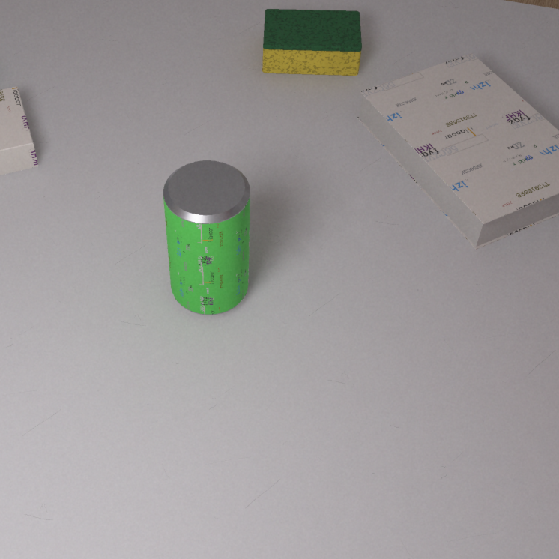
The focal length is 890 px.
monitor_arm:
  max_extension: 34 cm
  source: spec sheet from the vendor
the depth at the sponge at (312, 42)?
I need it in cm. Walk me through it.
Real span ≈ 10.1 cm
Opposite edges: (263, 41), (361, 43)
Span in pixels = √((361 - 263)² + (43 - 41)²) = 98 px
Distance = focal length × real span / span in pixels = 890 × 10.1 / 98 = 91.7 cm
